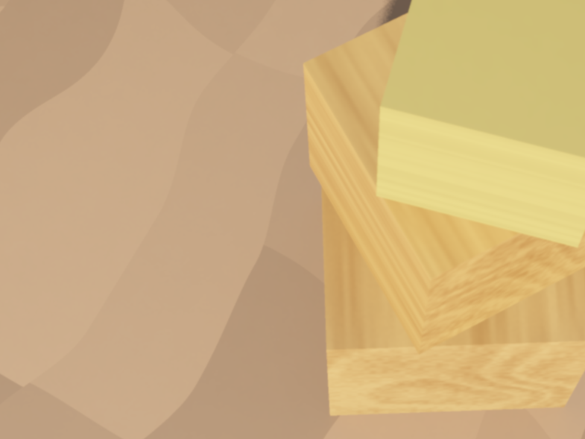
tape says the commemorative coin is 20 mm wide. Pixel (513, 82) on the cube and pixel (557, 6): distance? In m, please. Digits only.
0.012

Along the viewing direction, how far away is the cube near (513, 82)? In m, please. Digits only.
0.179

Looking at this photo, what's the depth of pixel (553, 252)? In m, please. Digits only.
0.222

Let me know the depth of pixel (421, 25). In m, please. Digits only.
0.183

